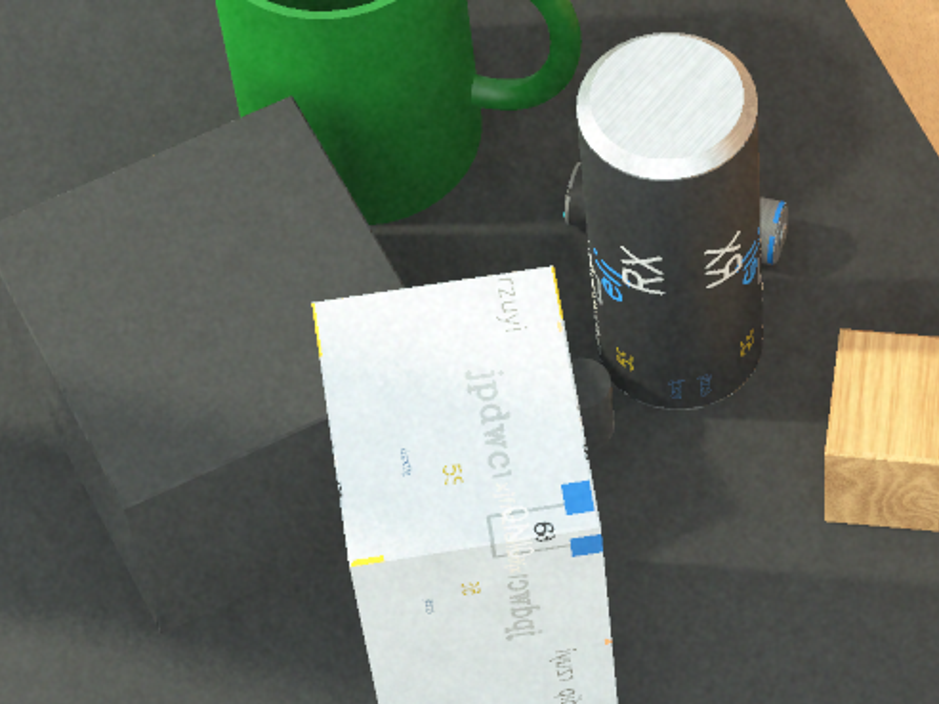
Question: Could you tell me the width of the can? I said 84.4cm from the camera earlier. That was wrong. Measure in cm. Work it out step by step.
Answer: Distance ≈ 117.1 cm
Edges: (586, 226), (758, 216)
Apparent size = √((758 - 586)² + (226 - 216)²) = 172 px
Focal length ≈ 3910 px
Real size = distance · apparent size / focal length = 117.1 · 172 / 3910 = 5.2 cm
